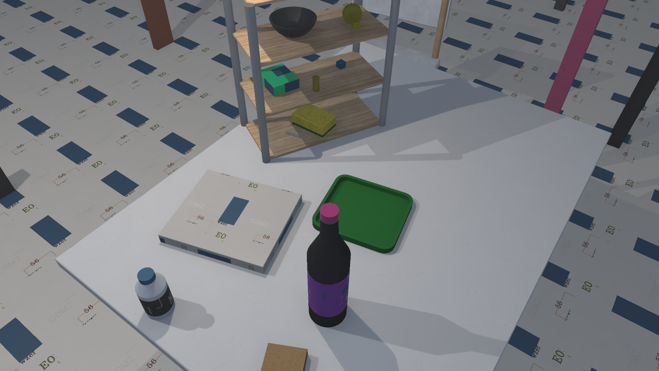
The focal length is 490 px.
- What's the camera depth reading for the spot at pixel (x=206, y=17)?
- Roughly 329.2 cm
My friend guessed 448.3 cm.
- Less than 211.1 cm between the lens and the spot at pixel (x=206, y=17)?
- No
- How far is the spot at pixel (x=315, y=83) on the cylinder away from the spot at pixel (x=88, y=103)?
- Roughly 187.1 cm
